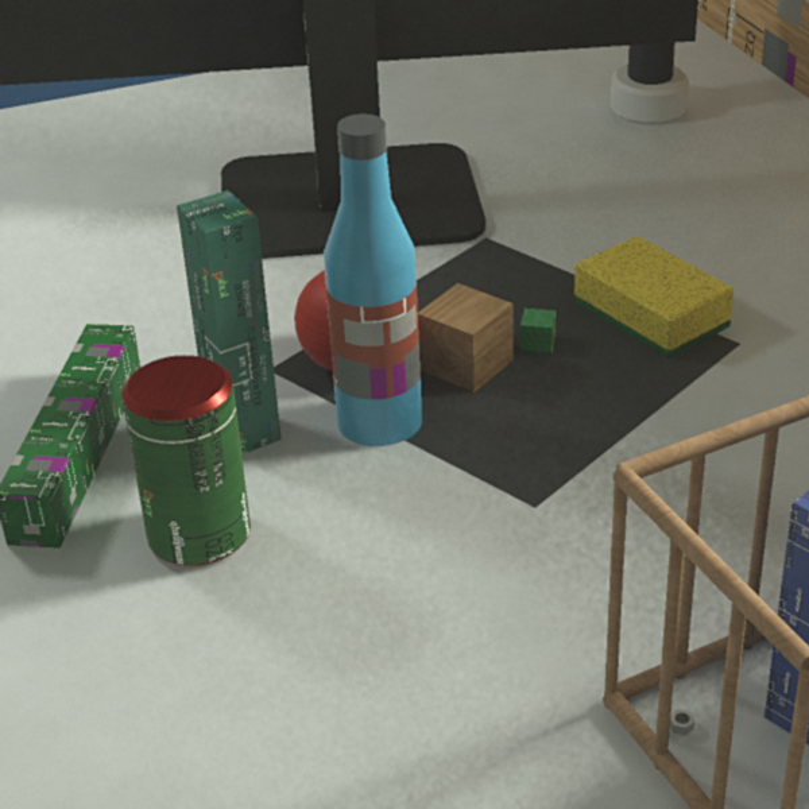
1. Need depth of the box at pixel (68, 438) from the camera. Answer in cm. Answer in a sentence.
I'd estimate 105.4 centimetres.
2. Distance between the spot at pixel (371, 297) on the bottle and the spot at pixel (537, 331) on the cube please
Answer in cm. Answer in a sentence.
It's about 19 centimetres.
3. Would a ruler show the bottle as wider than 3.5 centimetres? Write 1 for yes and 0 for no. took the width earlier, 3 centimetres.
0
